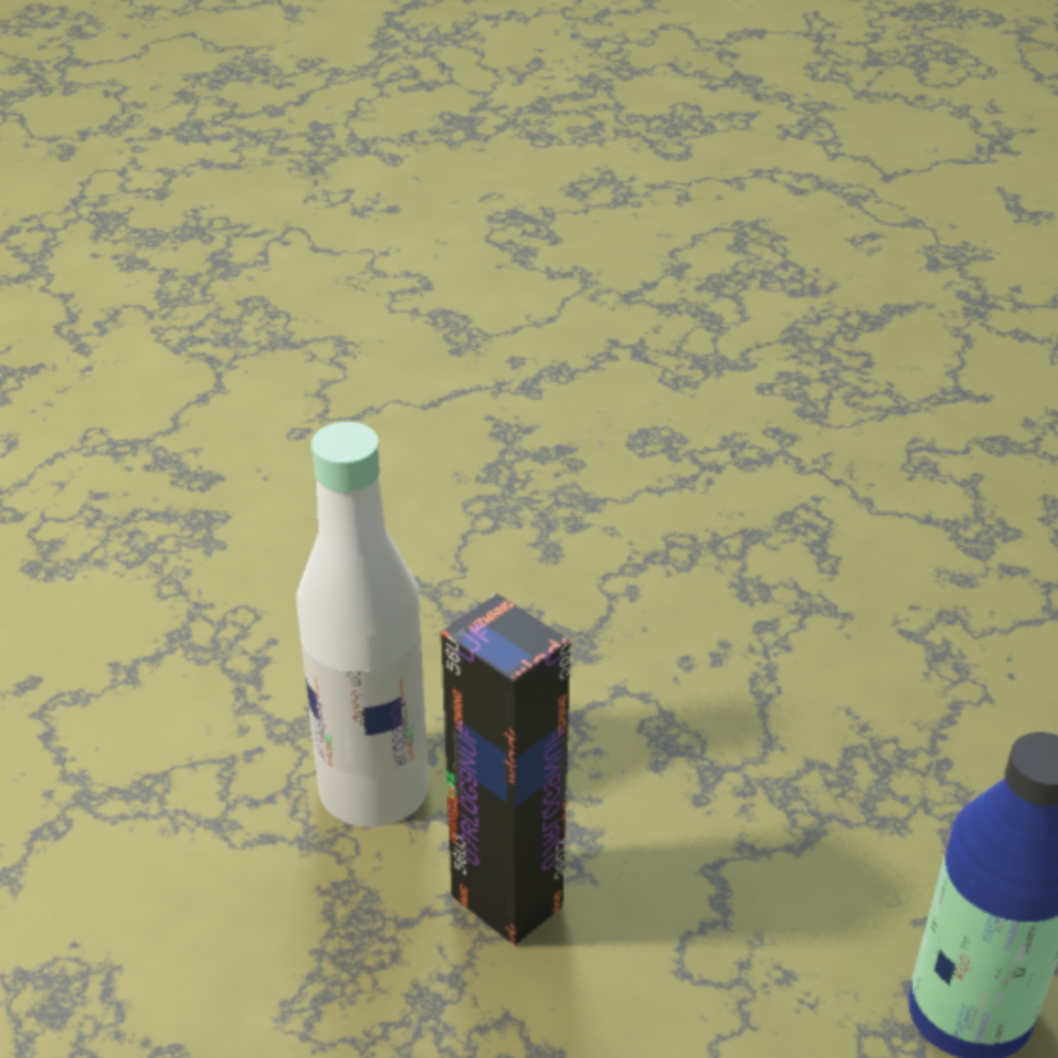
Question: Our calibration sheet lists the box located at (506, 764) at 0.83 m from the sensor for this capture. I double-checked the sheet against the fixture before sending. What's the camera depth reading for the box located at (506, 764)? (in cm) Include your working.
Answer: Depth = 83.0 cm (your figure)
So the depth is 83.0 cm.
